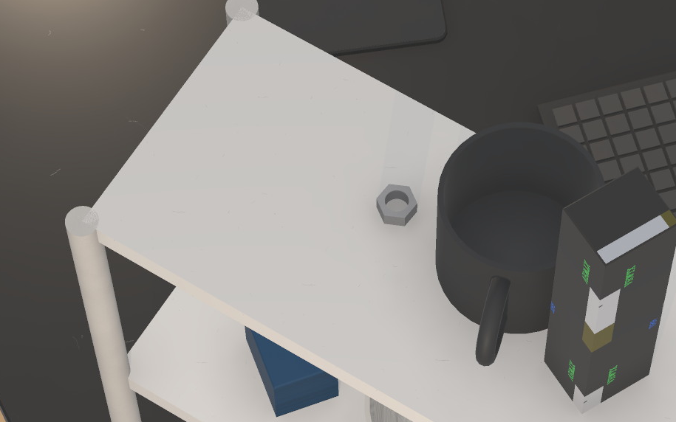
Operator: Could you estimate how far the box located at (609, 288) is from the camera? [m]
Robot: Roughly 1.32 metres from the viewpoint.
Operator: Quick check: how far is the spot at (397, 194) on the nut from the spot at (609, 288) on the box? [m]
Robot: Approximately 0.21 metres.
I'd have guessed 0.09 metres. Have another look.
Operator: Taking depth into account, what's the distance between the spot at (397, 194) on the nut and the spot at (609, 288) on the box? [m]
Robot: Around 0.21 metres.
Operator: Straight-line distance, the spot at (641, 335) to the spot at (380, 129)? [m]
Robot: It's about 0.21 metres.
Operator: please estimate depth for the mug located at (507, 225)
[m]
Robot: 1.5 metres from the camera.
